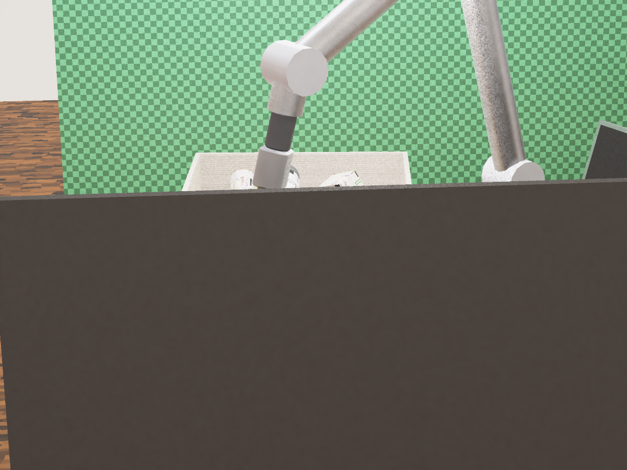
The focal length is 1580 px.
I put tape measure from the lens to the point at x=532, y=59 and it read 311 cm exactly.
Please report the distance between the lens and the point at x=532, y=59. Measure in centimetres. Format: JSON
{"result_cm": 311}
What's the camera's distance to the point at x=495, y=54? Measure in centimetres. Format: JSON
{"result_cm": 246}
